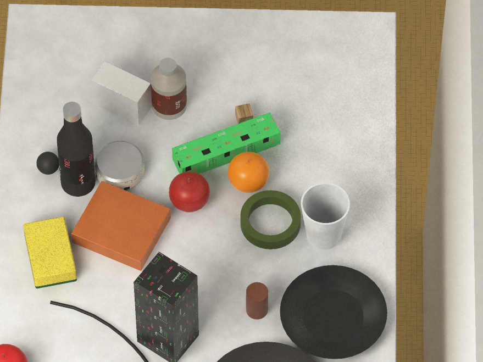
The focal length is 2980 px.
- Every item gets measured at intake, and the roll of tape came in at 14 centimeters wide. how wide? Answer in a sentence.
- The roll of tape measures 14 centimeters across.
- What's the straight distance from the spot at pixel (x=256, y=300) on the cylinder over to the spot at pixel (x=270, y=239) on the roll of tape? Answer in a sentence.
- Between the spot at pixel (x=256, y=300) on the cylinder and the spot at pixel (x=270, y=239) on the roll of tape, the distance is 20 centimeters.
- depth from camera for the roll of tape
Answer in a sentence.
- The distance between the lens and the roll of tape is 687 centimeters.
